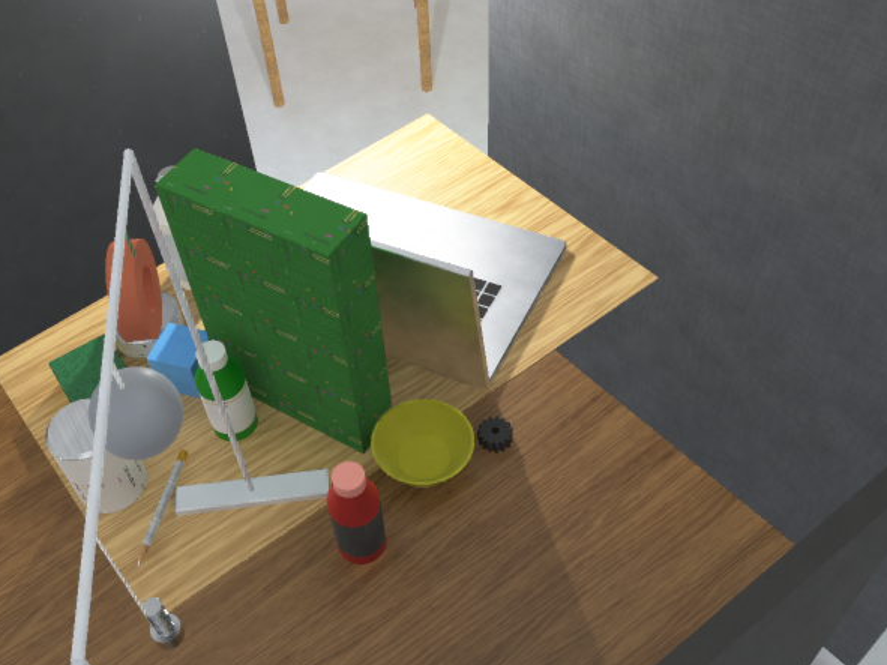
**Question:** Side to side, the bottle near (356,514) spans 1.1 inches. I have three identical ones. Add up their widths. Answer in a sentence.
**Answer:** That would be 3.3 inches.

